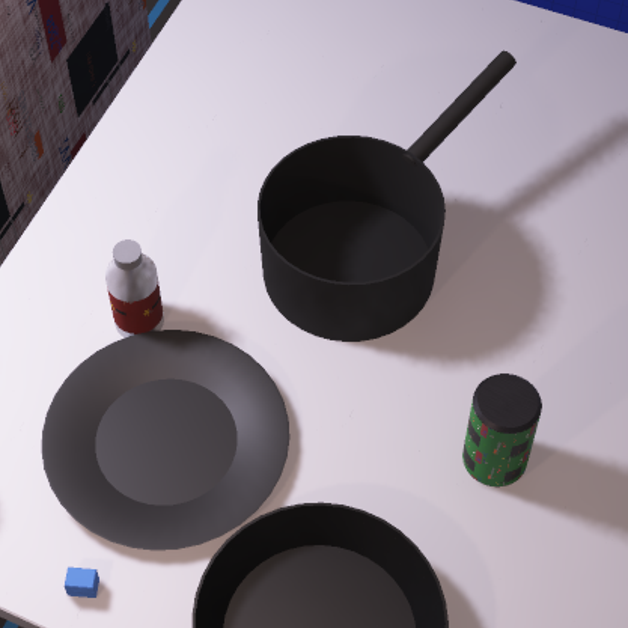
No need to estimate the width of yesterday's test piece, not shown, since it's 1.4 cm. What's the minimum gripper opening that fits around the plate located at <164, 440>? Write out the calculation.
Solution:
Depth ~ 149.4 cm
Edge pixels: (42, 440), (288, 440)
Size in pixels = 288 - 42 = 246 px
Focal length ~ 1440 px
Physical size = depth * size in pixels / focal length = 149.4 * 246 / 1440 = 25.5 cm
